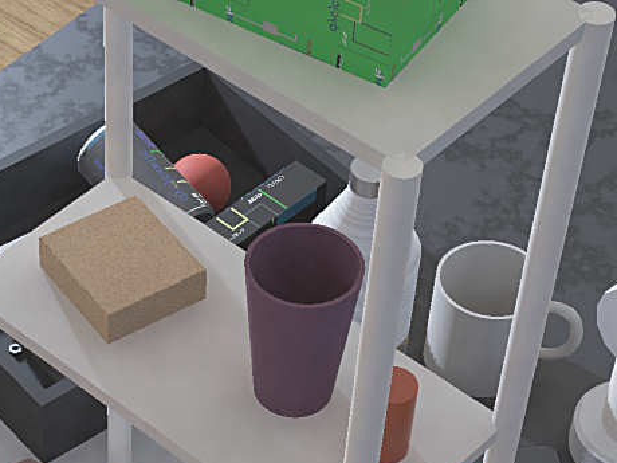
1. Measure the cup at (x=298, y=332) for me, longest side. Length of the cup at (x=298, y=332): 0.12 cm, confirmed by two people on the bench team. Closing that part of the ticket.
I think there's been a mix-up: it looks like 0.12 m, not 0.12 cm.
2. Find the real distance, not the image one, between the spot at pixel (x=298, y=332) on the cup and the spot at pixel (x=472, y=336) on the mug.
0.51 m
